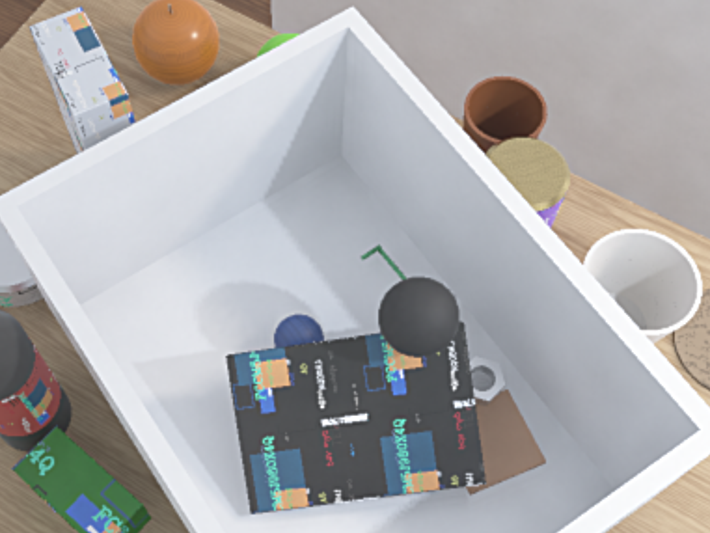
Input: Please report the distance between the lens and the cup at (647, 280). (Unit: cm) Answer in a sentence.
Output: The camera is 80.4 centimetres from the cup at (647, 280).
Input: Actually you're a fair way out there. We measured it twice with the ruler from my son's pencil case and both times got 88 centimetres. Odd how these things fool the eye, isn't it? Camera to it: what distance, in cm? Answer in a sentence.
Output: No need to estimate: it's 88 centimetres.
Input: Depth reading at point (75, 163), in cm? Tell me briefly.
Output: Depth: 73.8 centimetres.
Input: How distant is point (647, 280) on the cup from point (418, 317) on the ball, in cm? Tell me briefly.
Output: Straight line: 26 centimetres.
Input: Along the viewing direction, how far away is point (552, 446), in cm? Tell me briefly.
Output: Depth: 84.2 centimetres.
